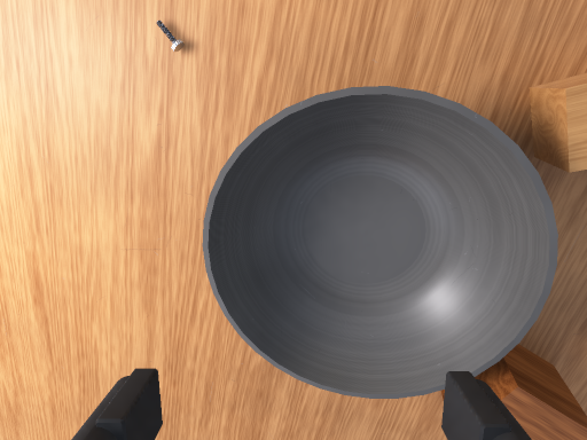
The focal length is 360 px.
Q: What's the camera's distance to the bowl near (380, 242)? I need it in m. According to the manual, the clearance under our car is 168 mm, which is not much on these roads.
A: 0.207
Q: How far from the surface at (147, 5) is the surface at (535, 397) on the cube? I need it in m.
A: 0.281
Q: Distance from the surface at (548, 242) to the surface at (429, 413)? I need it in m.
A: 0.162
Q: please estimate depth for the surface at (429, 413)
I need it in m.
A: 0.249
